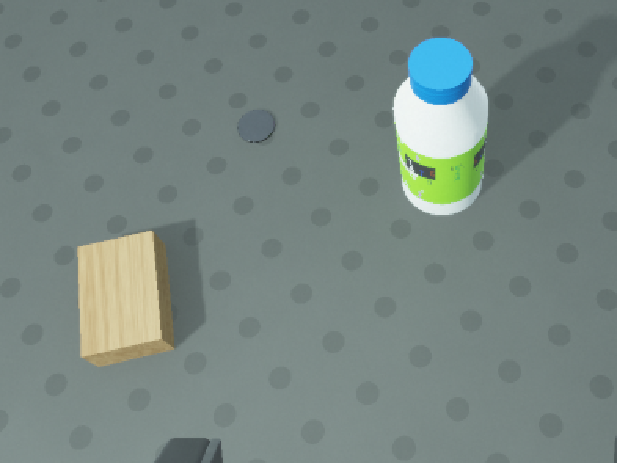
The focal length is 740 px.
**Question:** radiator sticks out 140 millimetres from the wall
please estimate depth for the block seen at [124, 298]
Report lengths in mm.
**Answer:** Roughly 423 millimetres.

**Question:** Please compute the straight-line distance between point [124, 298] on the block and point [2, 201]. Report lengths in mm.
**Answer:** Roughly 124 millimetres.

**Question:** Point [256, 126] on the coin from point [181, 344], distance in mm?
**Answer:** Roughly 144 millimetres.

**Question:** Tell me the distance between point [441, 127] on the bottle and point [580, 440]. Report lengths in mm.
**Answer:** Roughly 176 millimetres.

